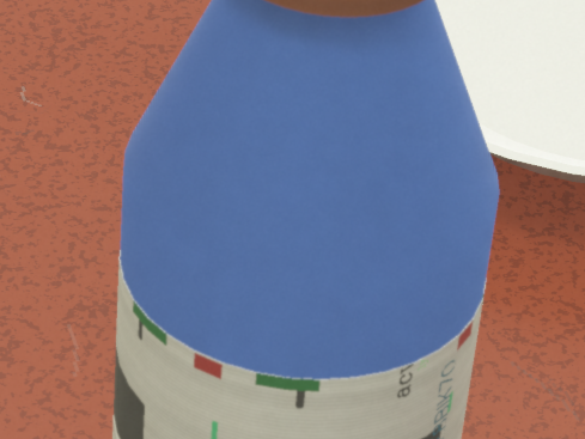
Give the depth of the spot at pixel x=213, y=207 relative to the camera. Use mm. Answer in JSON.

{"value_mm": 307}

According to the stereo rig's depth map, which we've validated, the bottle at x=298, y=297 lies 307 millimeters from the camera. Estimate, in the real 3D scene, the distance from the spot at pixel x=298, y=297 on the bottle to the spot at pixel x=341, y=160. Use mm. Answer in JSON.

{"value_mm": 19}

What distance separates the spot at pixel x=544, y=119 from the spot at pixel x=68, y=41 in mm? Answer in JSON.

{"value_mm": 112}

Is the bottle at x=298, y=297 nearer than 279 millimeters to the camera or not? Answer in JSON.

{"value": false}

